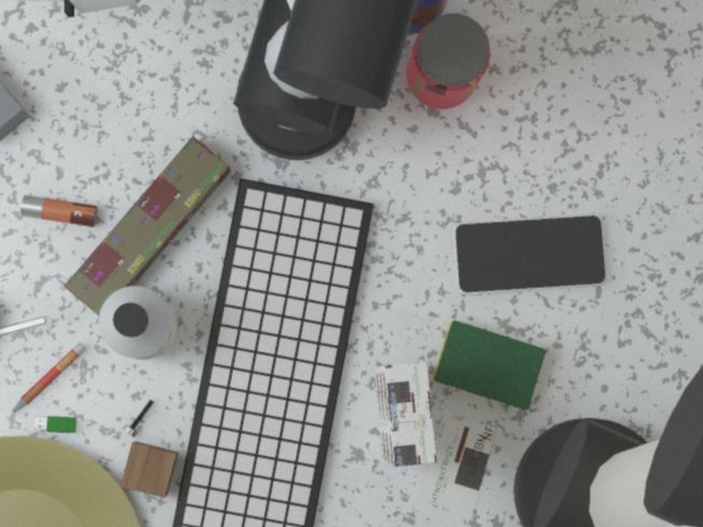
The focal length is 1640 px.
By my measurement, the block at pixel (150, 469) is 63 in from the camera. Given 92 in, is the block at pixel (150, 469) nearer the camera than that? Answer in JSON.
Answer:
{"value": true}
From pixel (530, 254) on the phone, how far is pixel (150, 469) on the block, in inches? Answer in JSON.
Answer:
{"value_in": 17.2}
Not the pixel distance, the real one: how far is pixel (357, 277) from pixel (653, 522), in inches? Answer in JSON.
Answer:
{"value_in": 19.5}
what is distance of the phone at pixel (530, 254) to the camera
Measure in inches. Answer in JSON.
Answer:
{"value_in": 65.6}
